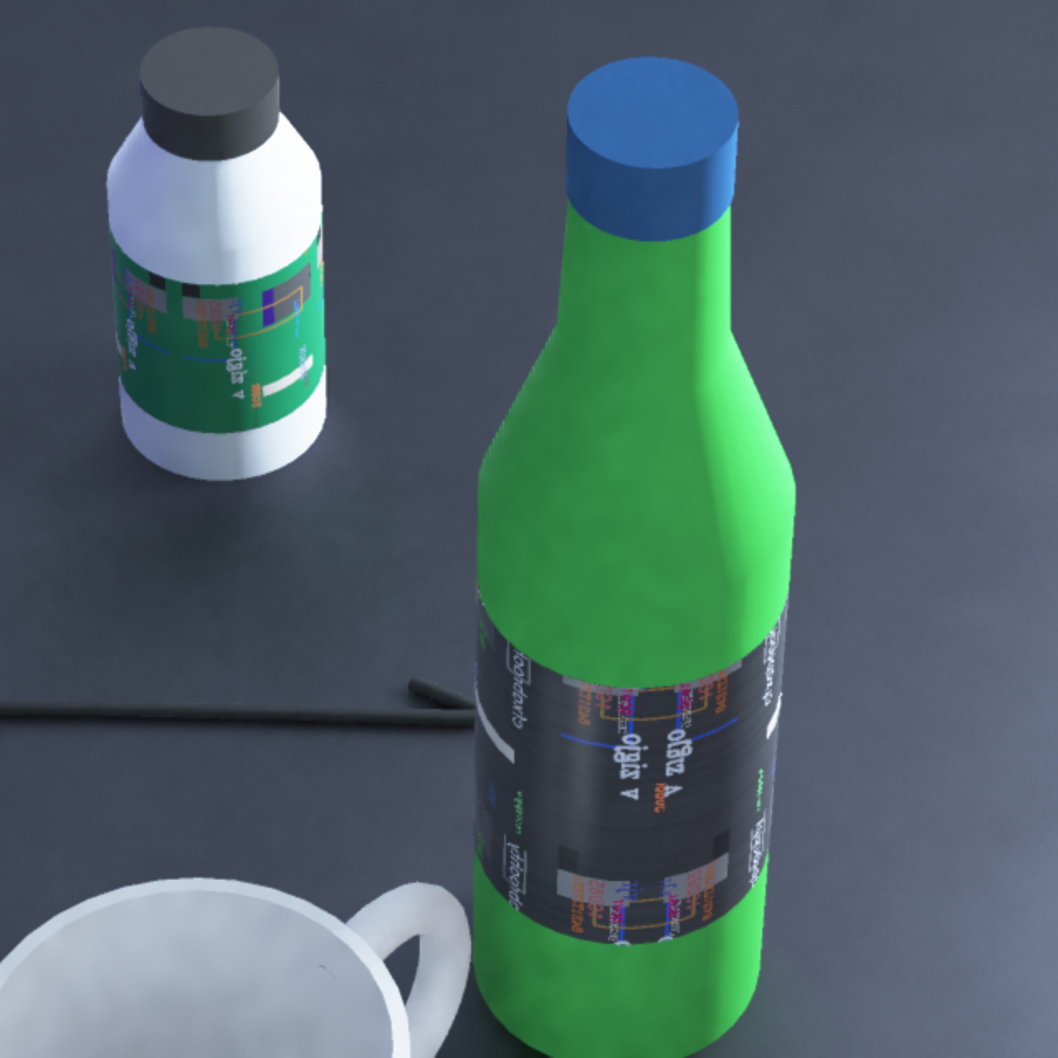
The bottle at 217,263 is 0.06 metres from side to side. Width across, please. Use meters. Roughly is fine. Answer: 0.06
